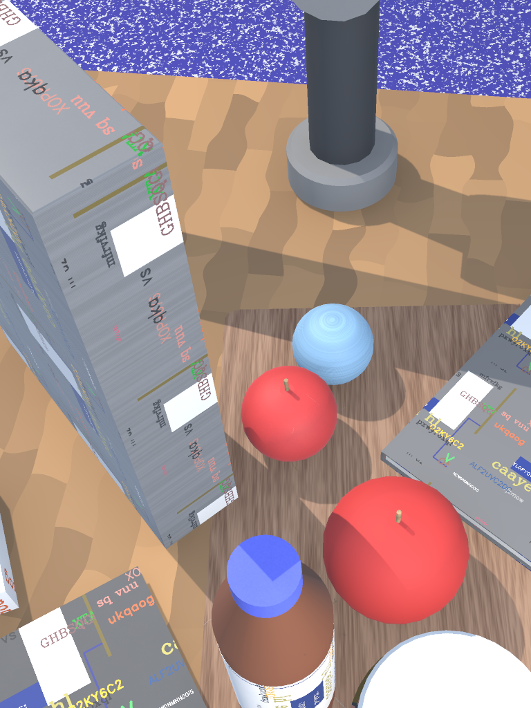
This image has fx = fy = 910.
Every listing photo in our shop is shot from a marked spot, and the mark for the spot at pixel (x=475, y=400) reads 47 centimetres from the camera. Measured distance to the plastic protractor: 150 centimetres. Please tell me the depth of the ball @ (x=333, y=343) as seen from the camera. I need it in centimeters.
Depth: 46 centimeters.

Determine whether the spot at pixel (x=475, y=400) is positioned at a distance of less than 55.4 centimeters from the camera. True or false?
True.

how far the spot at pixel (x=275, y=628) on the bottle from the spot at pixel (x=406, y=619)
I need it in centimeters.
I get 10.4 centimeters.

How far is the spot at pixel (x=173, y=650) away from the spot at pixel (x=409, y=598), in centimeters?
It comes to 11 centimeters.

